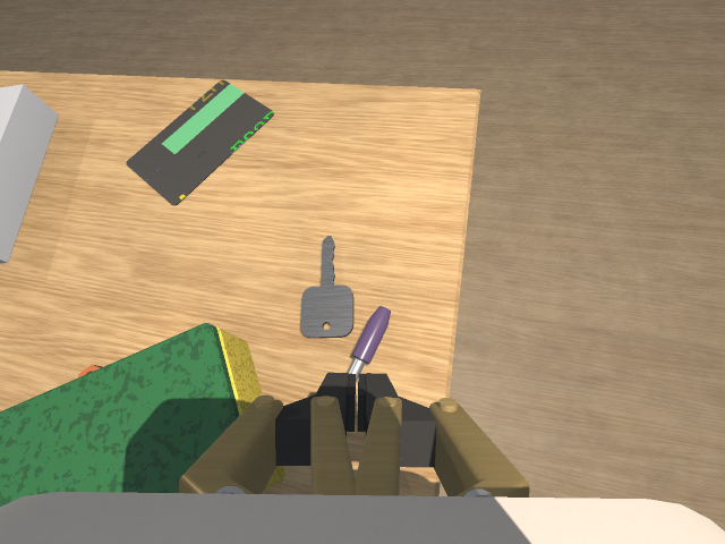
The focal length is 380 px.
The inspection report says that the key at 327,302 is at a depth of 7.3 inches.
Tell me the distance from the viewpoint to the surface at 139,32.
58.3 inches.
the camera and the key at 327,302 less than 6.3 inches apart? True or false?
False.
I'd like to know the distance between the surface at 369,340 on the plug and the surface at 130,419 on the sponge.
3.8 inches.
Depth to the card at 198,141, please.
9.4 inches.
